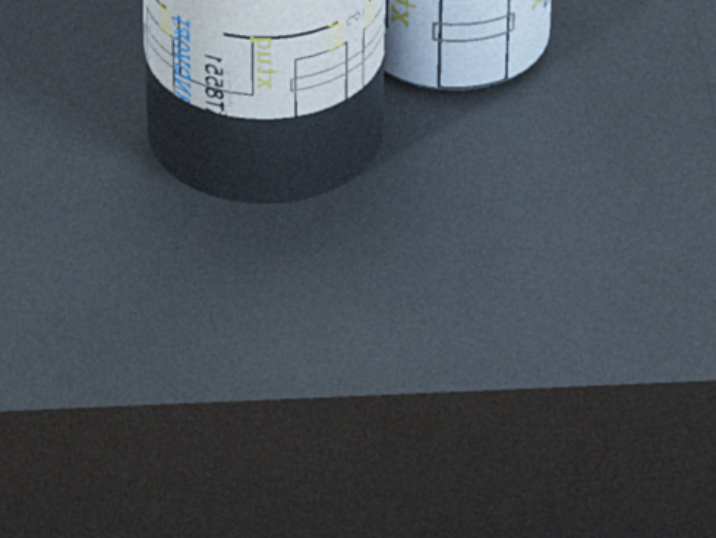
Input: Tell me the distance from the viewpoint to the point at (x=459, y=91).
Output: Approx. 167 centimeters
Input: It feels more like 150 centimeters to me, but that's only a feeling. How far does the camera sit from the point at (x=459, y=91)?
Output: Approx. 167 centimeters
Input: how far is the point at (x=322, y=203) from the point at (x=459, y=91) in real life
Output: Approx. 8 centimeters
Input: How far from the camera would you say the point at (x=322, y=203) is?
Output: Approx. 162 centimeters
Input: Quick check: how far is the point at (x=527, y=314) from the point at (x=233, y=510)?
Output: Approx. 13 centimeters
